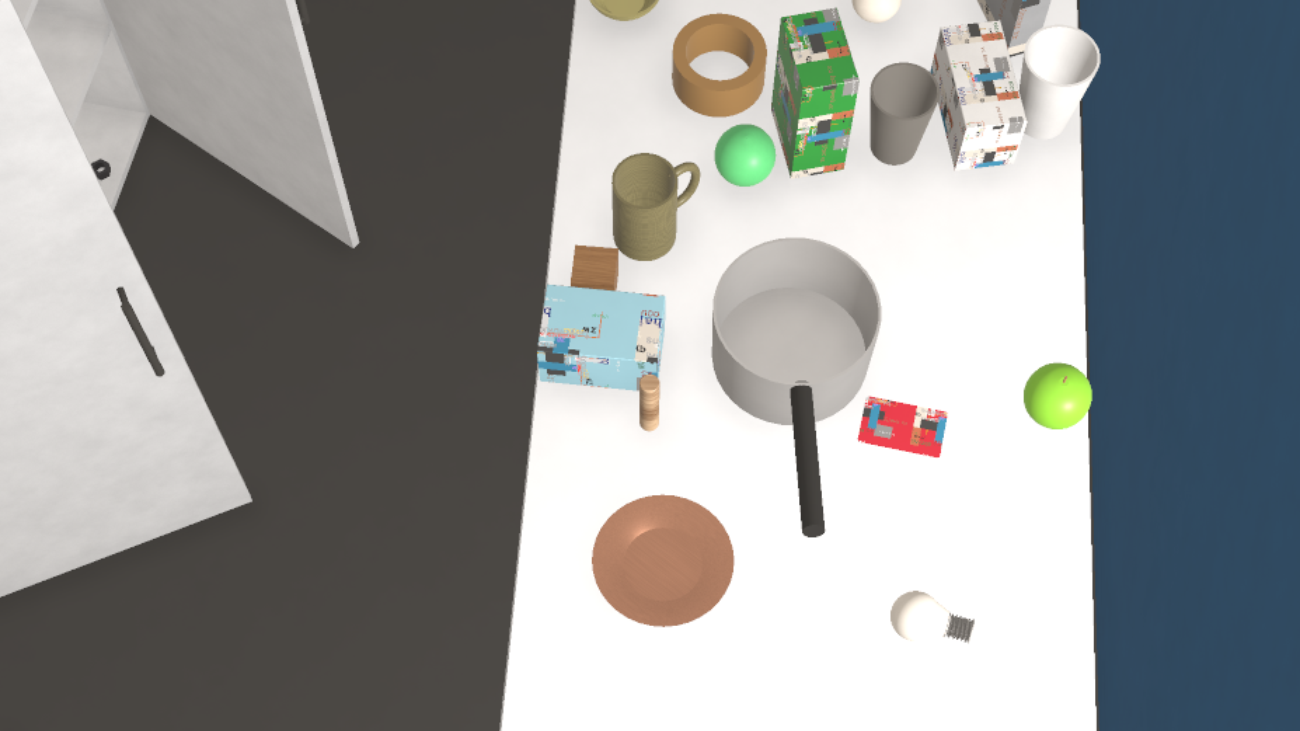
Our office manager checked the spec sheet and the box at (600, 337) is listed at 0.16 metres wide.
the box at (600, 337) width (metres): 0.16
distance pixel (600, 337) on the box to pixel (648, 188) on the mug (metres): 0.26
